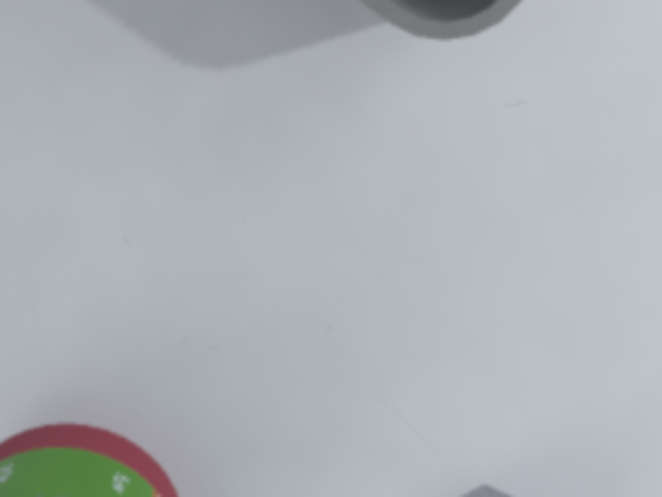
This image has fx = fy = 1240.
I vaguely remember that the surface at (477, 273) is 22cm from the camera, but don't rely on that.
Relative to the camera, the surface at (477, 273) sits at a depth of 35cm.
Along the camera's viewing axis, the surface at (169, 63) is 32cm out.
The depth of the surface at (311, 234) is 34cm.
